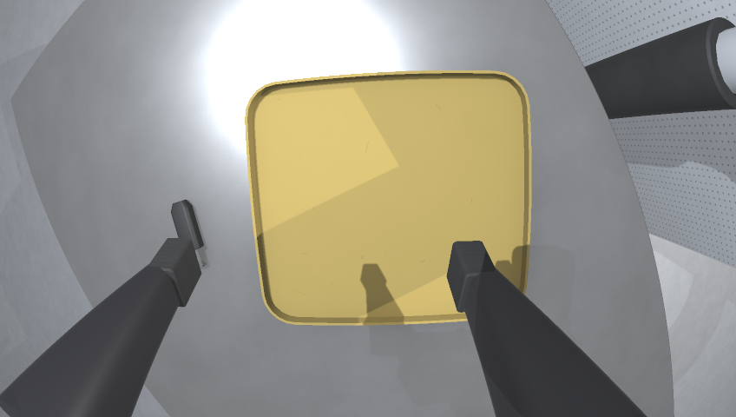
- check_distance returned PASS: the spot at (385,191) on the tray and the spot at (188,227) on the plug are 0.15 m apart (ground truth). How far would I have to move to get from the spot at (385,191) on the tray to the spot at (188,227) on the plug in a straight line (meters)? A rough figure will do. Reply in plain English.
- 0.15 m
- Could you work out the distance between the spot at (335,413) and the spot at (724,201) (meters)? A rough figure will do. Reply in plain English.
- It comes to 0.68 m.
